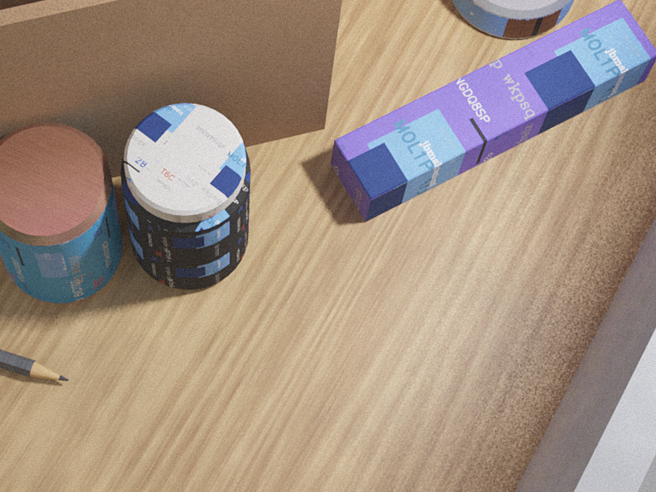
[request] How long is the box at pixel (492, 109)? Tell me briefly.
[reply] 21.1 cm or so.
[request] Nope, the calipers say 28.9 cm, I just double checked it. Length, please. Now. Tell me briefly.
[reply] 28.9 cm.
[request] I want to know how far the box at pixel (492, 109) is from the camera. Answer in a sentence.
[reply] The camera is 134.8 cm from the box at pixel (492, 109).
